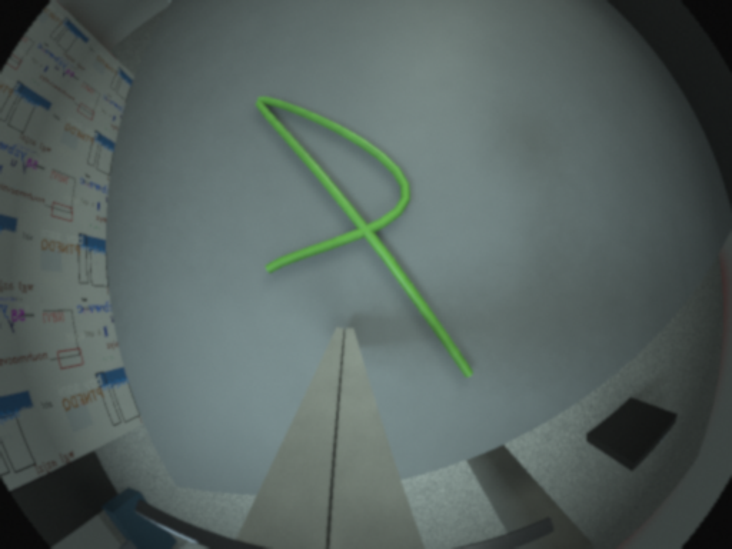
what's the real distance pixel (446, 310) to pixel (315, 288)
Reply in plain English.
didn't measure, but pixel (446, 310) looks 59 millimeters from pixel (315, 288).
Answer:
About 76 millimeters.
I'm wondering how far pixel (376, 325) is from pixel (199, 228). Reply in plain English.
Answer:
About 134 millimeters, straight-line.
